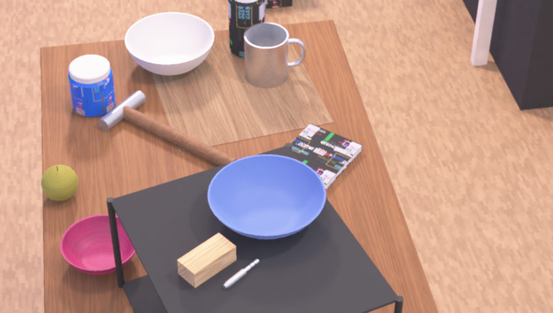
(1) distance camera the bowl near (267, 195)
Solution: Approximately 1.72 m.
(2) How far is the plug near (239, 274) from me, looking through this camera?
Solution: Depth: 1.59 m.
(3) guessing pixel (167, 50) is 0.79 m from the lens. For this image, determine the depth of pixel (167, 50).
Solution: It's 2.34 m away.
